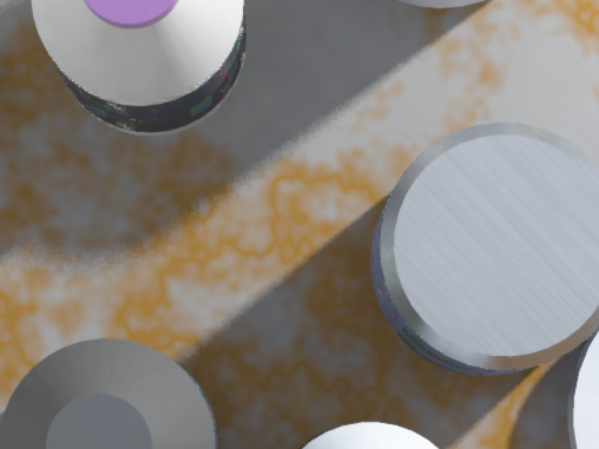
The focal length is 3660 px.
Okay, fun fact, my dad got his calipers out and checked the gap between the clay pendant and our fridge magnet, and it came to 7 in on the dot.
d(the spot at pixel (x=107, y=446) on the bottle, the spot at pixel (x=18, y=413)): 2 in
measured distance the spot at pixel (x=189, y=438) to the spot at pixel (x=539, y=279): 5 in
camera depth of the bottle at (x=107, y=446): 41 in
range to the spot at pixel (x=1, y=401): 47 in
